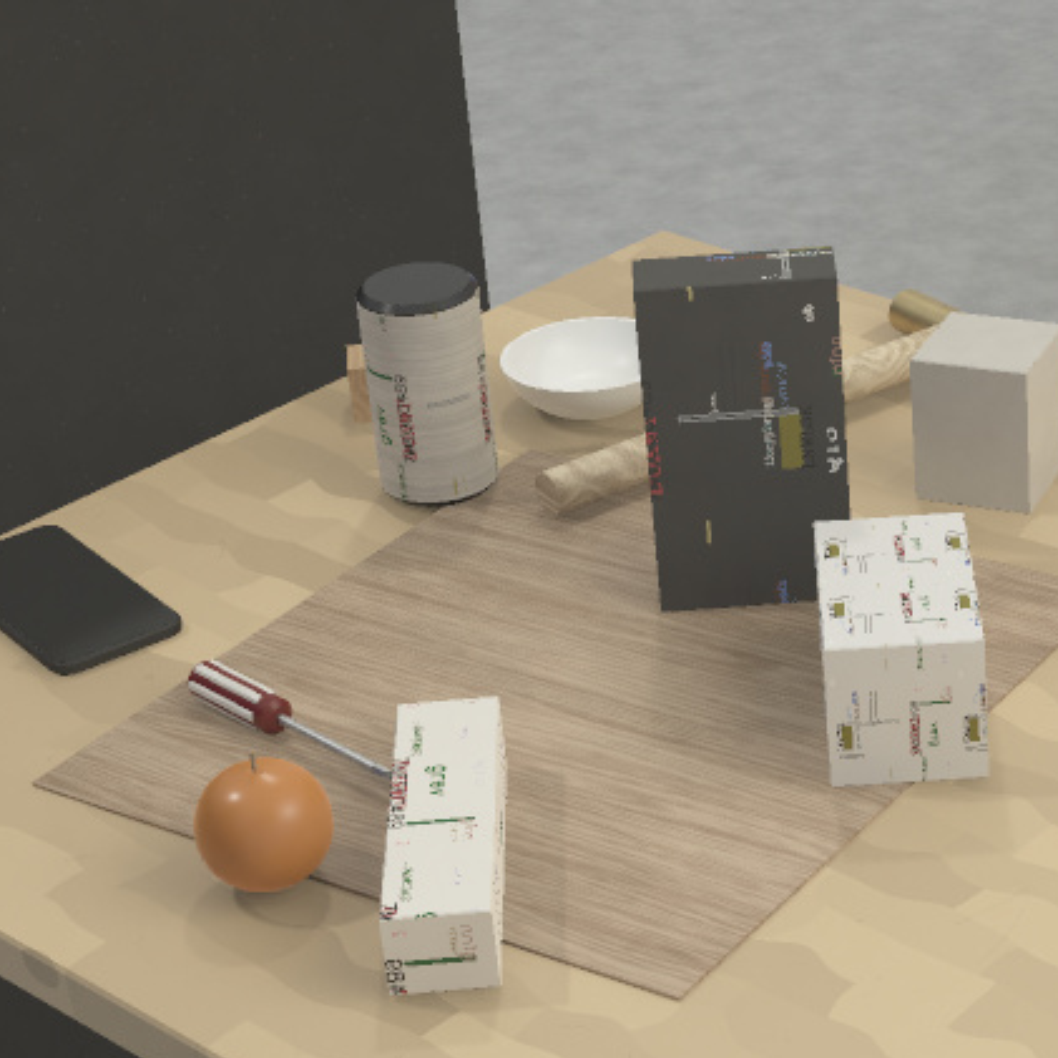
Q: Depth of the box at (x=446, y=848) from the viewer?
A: approximately 4.7 ft
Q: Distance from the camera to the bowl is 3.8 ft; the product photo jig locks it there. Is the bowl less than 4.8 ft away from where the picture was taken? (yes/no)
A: yes
